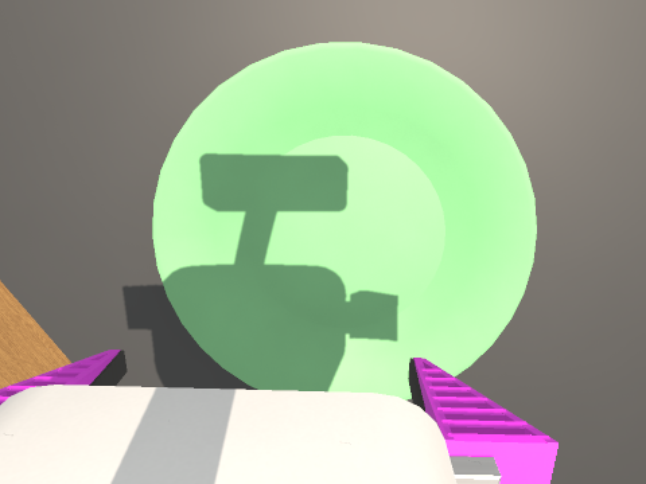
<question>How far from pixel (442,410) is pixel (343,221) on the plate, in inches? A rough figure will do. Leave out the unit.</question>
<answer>6</answer>
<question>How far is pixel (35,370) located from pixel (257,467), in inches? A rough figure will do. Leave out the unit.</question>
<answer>64</answer>
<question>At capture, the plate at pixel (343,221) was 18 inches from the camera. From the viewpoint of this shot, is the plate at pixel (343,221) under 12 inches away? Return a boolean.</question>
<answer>False</answer>
